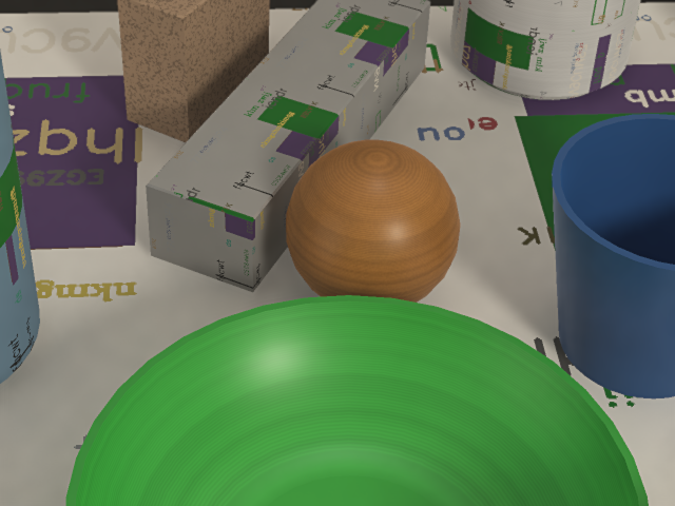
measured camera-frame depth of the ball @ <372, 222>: 50.1 cm.
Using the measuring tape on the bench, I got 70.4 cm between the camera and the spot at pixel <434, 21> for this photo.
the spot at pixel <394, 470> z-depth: 48.3 cm.
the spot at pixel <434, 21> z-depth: 70.4 cm.
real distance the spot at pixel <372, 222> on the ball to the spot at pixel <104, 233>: 13.2 cm.
